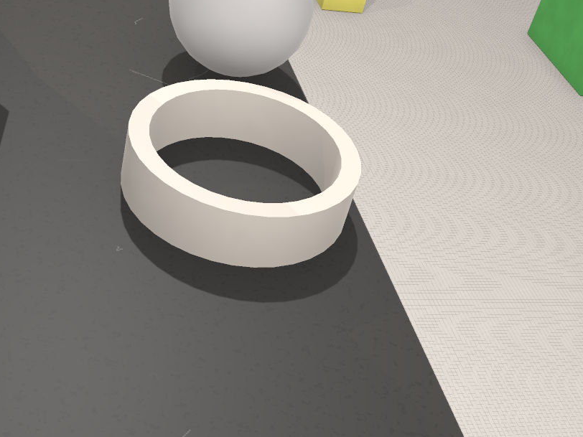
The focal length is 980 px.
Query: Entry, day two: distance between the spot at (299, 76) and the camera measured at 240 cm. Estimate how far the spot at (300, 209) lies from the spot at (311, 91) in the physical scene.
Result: I get 202.3 cm.
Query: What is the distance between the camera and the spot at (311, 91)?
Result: 235.4 cm.
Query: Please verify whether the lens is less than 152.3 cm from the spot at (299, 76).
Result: Nope
